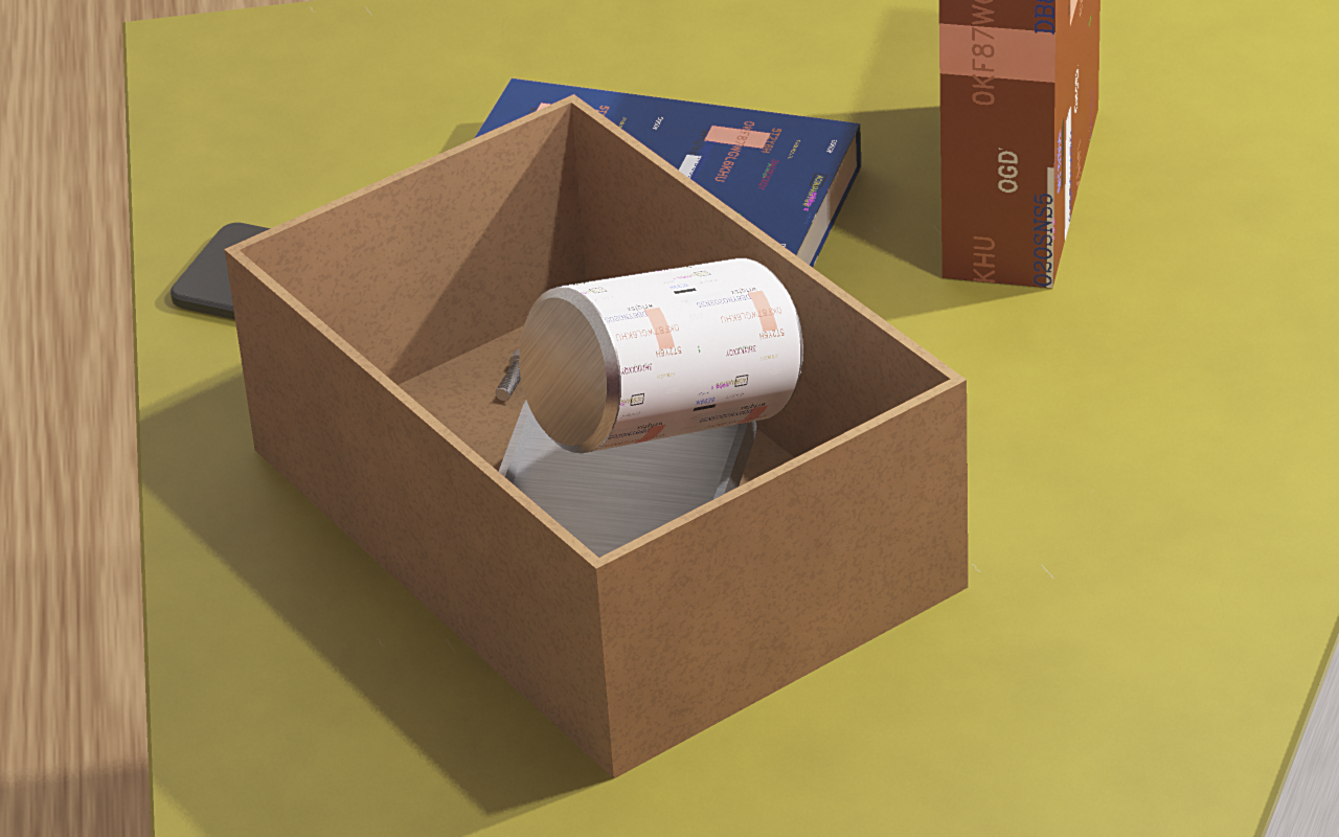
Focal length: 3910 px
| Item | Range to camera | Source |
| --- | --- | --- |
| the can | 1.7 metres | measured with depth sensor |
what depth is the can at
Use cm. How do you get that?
Distance ≈ 170.0 cm, as given
So the depth is 170.0 cm.
